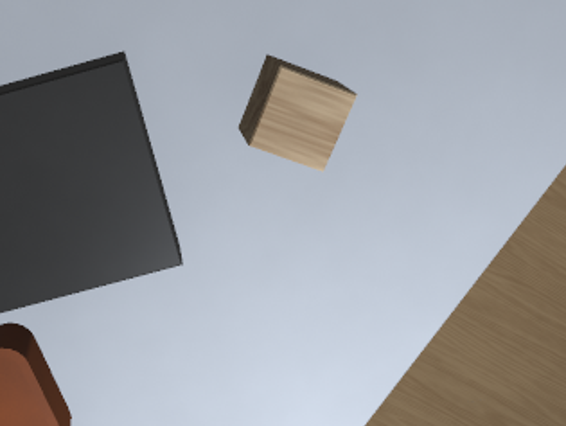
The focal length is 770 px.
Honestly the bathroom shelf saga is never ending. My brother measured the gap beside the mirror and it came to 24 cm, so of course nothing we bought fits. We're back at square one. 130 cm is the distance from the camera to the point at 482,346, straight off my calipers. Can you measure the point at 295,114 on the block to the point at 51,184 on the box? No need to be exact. 10 cm
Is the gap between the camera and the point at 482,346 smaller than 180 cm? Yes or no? Yes
